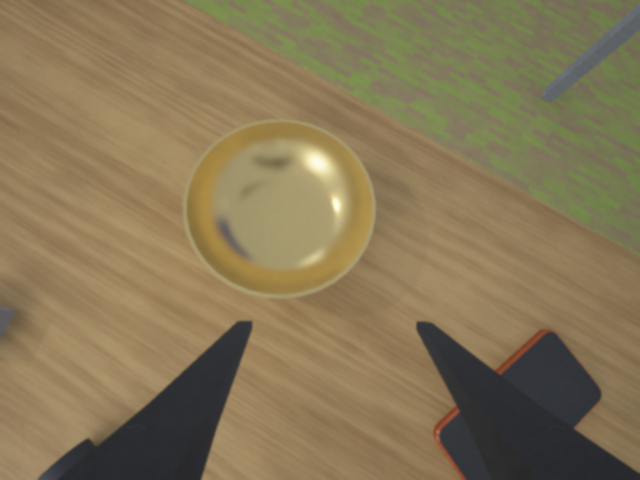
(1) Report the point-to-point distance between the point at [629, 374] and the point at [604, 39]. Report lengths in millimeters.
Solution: Approx. 1589 mm
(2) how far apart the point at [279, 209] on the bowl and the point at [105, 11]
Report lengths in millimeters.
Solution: Approx. 306 mm
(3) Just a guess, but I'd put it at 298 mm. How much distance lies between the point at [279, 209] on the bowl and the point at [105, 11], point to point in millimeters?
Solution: Approx. 306 mm
